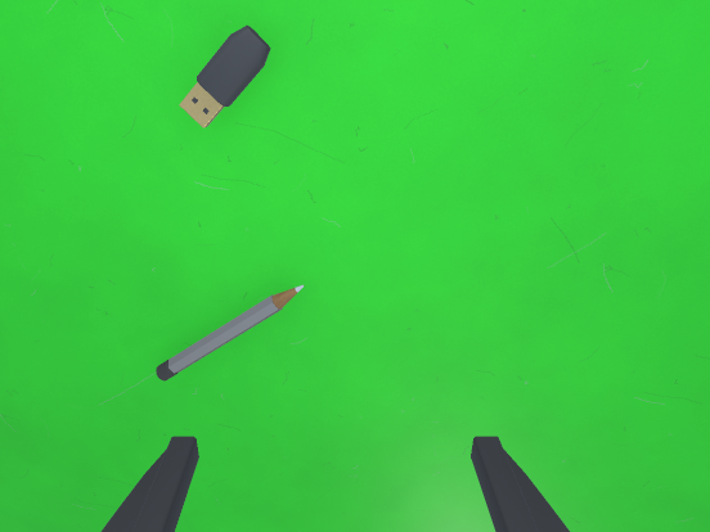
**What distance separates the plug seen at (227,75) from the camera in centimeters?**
Approx. 16.2cm

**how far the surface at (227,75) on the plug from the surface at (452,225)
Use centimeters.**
Approx. 10.3cm

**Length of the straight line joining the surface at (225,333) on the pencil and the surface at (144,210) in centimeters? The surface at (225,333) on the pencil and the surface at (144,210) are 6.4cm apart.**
6.4cm

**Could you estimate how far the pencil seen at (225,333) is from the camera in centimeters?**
Approx. 20.9cm

